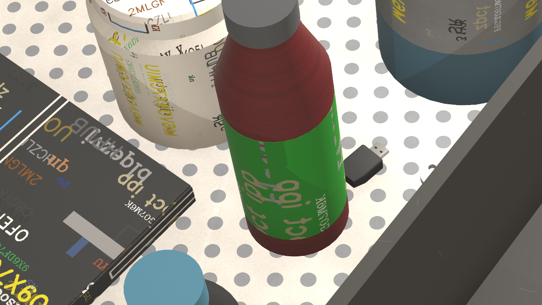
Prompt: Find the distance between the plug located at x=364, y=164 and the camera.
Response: Estimated at 69.4 cm.

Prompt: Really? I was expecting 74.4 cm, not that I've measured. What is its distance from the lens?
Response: I'd say 69.4 cm.

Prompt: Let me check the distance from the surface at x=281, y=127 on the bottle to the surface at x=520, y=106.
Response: Just about 9.7 cm.

